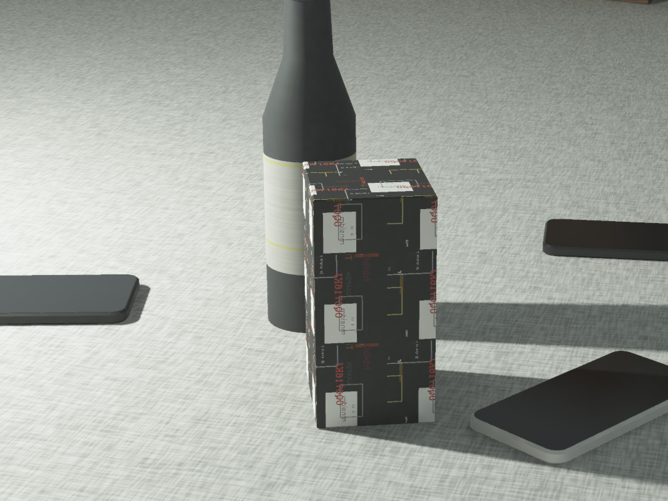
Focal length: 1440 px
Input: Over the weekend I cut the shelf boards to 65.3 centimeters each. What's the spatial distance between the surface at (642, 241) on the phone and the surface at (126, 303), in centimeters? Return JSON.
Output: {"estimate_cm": 39}
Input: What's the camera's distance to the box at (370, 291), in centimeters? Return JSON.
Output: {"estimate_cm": 78.1}
